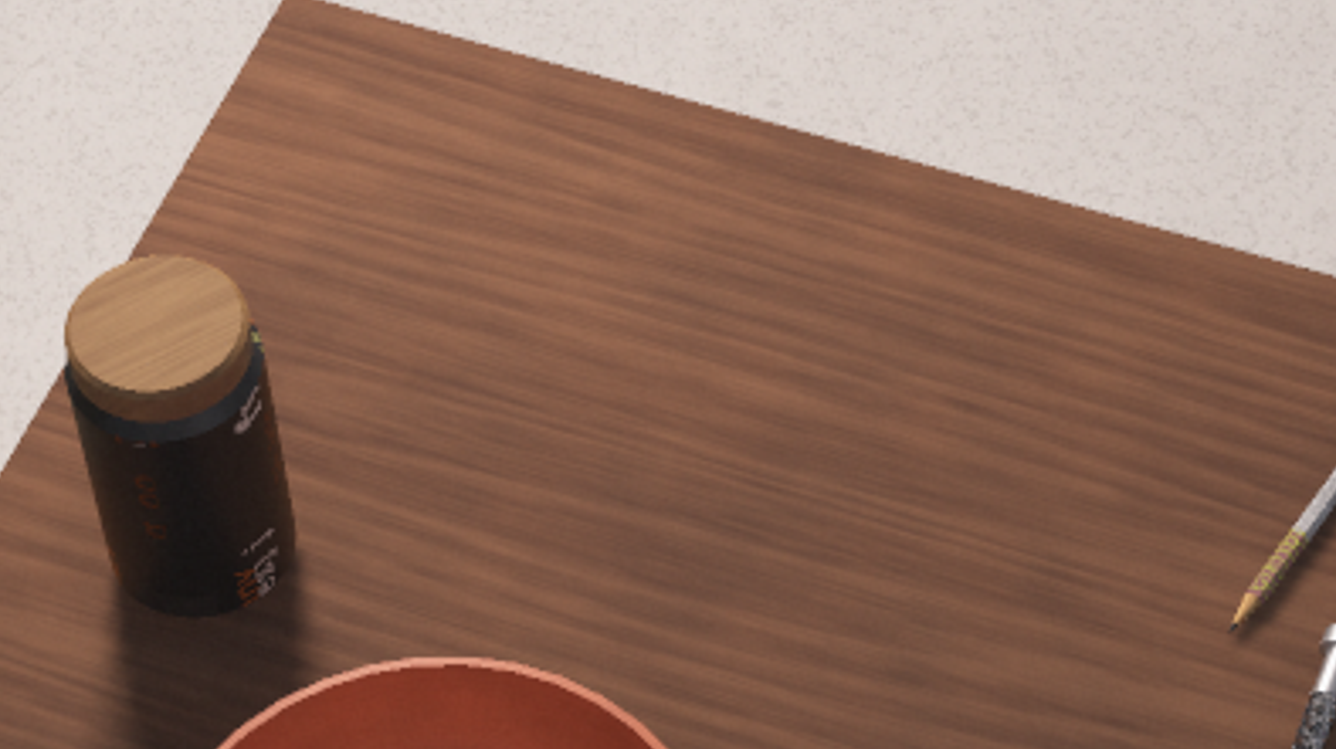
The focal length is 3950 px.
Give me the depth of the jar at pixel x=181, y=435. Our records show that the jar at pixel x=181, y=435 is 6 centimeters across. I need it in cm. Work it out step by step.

True span = 6.0 cm, as given
Edge pixels: (85, 460), (273, 413)
Apparent span = sqrt((273 - 85)^2 + (460 - 413)^2) = 194 px
Depth = focal length * true span / apparent span = 3950 * 6.0 / 194 = 122.2 cm
